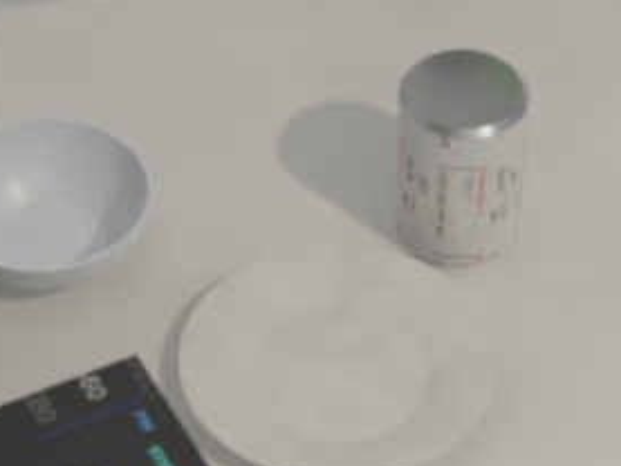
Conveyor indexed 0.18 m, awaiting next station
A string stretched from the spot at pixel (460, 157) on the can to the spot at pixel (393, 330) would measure 0.11 m.
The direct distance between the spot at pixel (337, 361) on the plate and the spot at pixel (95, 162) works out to 0.2 m.
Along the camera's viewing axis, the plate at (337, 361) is 1.68 m out.
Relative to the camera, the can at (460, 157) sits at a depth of 1.67 m.
